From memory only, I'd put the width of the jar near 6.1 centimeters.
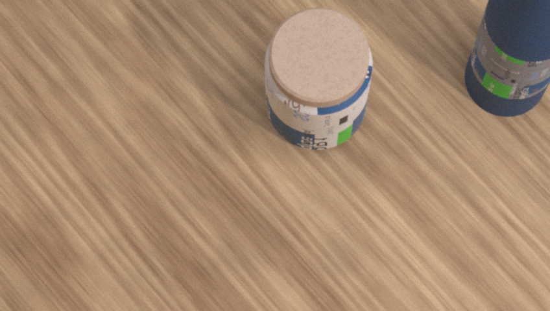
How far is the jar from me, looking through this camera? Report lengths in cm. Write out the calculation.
Actual size ≈ 7.0 cm
Edge pixels: (265, 78), (370, 78)
Apparent size = 370 - 265 = 105 px
Focal length ≈ 1470 px
Distance from the camera = focal length × actual size / apparent size = 1470 × 7.0 / 105 = 98.0 cm
